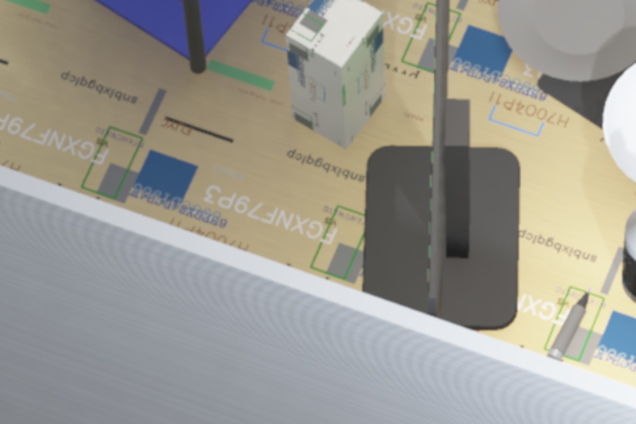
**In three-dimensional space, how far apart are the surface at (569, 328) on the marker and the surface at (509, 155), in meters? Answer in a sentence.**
The surface at (569, 328) on the marker and the surface at (509, 155) are 0.22 m apart.

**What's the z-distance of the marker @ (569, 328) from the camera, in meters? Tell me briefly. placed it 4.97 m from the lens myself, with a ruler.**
Measured from the camera, the marker @ (569, 328) is 4.97 m away.

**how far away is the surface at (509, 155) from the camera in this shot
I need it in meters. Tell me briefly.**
The surface at (509, 155) sits 5.07 m from the camera.

